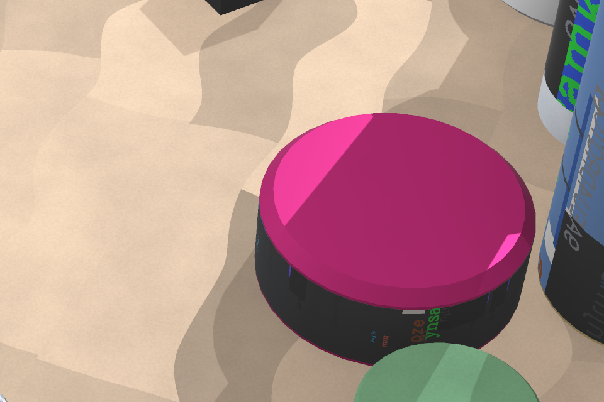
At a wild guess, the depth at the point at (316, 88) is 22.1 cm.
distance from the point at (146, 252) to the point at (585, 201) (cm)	14.1
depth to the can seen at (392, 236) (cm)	50.3
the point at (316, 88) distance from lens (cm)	60.5
